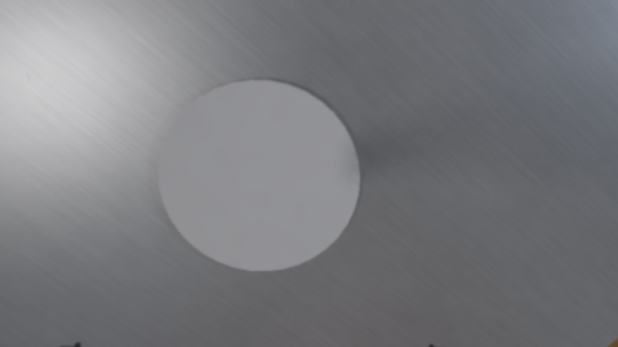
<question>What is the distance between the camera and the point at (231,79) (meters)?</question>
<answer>0.221 m</answer>
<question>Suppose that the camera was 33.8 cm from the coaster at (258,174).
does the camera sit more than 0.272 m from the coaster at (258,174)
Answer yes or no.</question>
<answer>yes</answer>
